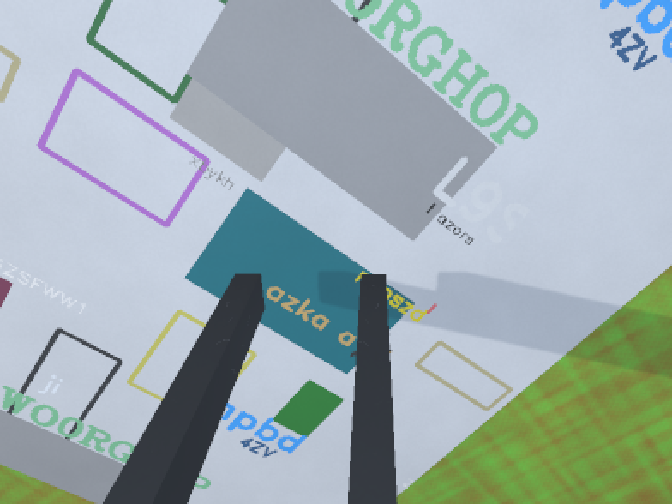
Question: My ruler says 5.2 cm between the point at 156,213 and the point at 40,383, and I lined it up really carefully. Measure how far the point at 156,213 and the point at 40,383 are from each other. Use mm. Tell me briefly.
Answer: The answer is 52 millimeters.

